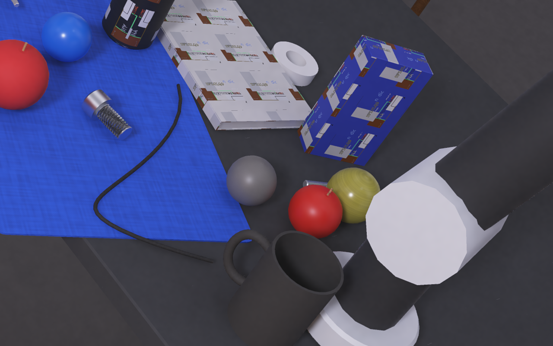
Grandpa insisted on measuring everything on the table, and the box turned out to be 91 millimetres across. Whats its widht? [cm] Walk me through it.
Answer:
True size = 9.1 cm (your figure)
There's nothing to calculate: the width is 9.1 cm.
